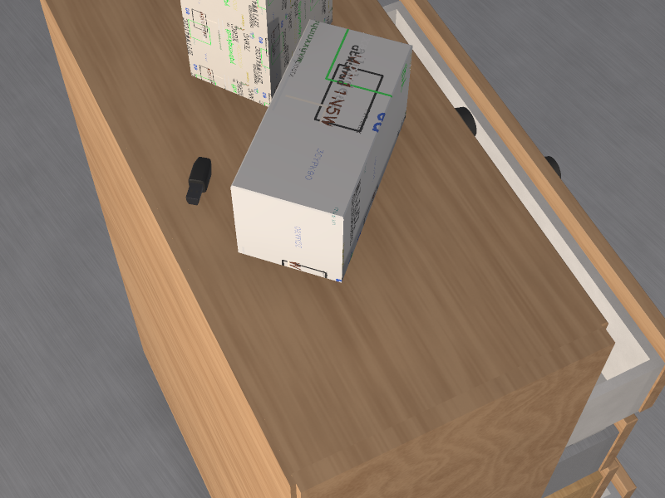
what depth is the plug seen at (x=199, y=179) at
About 71.6 cm
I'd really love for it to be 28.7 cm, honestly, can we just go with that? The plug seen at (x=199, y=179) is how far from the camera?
About 71.6 cm
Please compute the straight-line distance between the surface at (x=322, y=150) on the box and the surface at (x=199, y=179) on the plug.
About 10 cm
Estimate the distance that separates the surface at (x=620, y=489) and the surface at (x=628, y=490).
About 1.3 cm
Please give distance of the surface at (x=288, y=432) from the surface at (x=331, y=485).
About 3.9 cm
